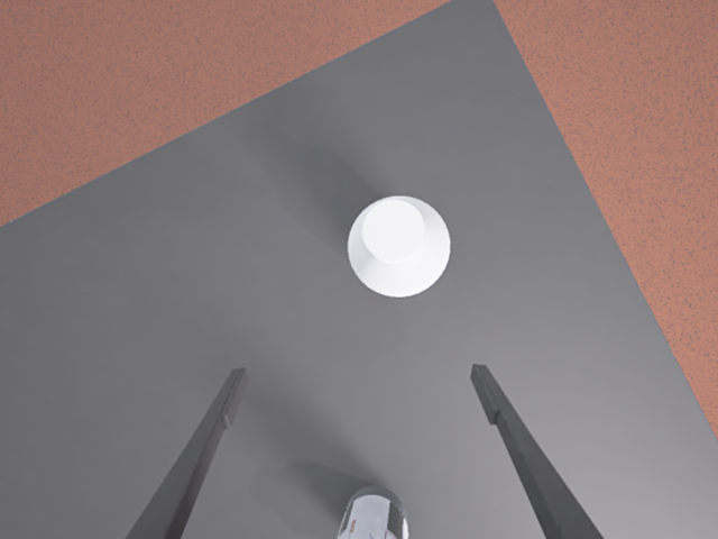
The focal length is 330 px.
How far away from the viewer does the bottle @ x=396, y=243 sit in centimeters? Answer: 15.8cm, roughly.
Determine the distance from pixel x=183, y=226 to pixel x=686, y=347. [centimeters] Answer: About 141.5cm.
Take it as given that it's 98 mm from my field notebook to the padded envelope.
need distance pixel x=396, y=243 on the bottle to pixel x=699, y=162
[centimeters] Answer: Approximately 144.6cm.
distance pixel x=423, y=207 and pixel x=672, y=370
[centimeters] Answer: They're about 27.1cm apart.
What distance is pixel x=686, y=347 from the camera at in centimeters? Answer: Maybe 102.6cm.
